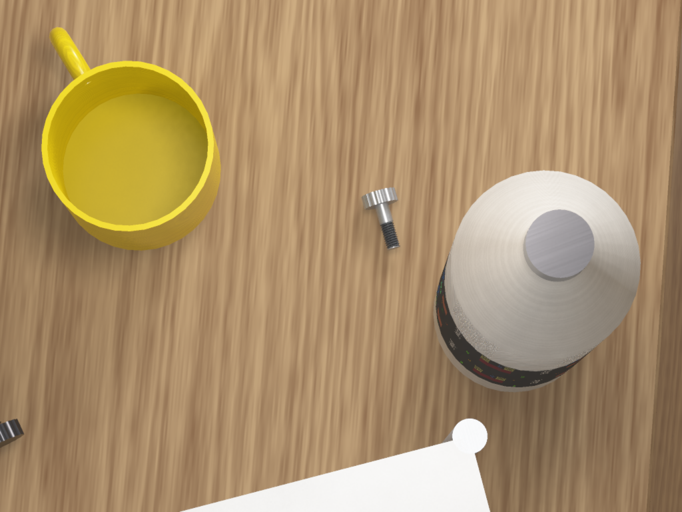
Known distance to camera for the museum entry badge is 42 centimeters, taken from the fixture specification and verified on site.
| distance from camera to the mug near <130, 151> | 146 centimeters |
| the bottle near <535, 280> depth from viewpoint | 117 centimeters |
